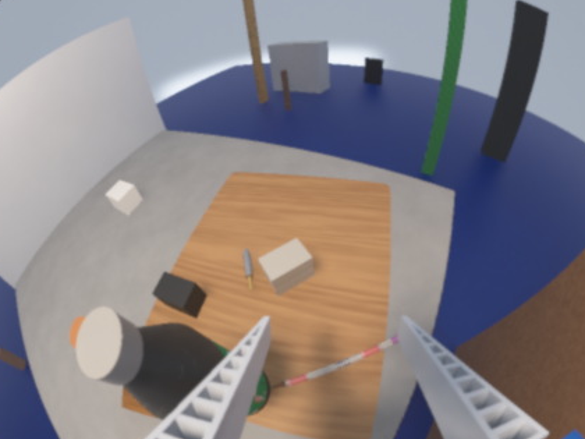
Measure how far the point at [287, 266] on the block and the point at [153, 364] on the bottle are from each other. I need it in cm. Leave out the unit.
17.2
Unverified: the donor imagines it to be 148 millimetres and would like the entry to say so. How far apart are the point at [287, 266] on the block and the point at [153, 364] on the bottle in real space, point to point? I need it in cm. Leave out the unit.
17.2
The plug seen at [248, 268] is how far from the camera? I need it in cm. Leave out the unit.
27.7
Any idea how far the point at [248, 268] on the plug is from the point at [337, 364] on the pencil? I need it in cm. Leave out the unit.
14.7
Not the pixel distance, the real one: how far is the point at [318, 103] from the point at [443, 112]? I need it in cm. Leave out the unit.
159
